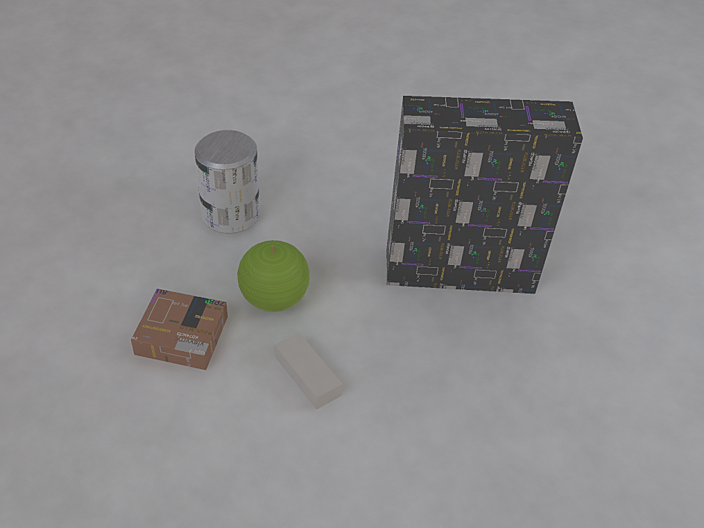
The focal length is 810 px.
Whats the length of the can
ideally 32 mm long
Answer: approximately 125 mm
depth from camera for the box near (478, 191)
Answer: approximately 821 mm
